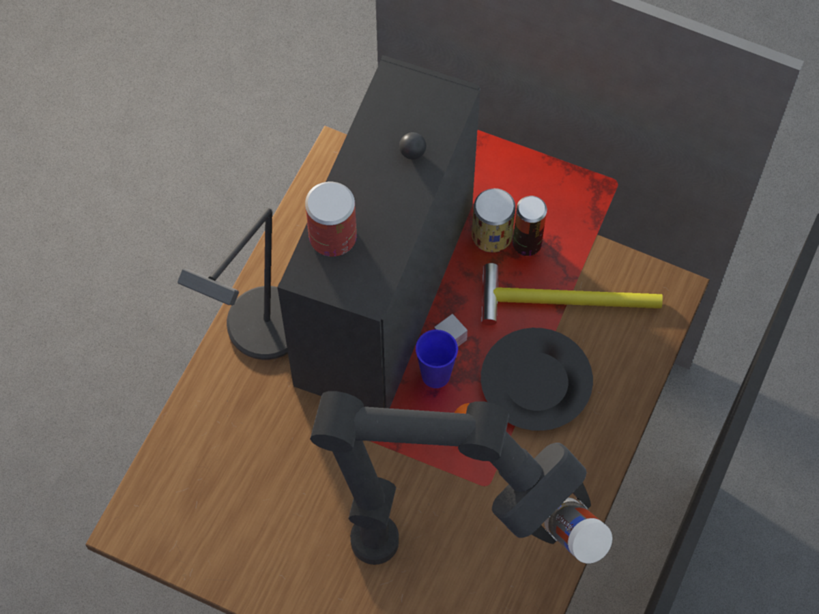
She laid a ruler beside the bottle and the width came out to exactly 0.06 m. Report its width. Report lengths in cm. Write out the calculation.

True span = 6.0 cm (given)
So the width is 6.0 cm.
